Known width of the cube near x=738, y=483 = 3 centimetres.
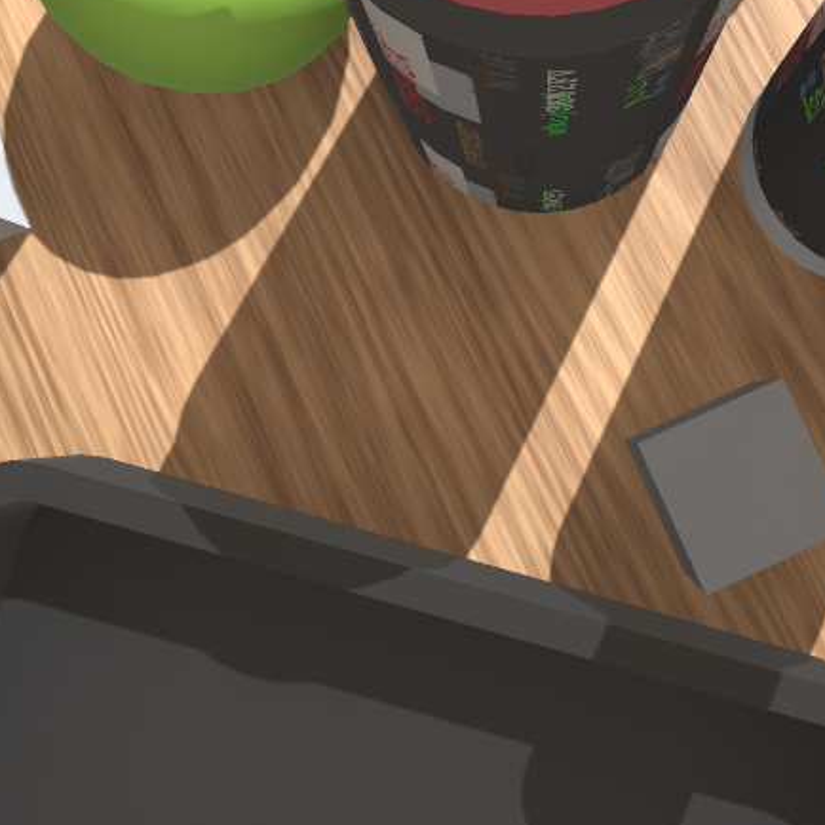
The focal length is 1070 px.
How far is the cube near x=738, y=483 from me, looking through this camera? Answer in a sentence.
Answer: It's 19 centimetres away.
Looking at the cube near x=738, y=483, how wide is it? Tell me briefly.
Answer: 3 centimetres wide.
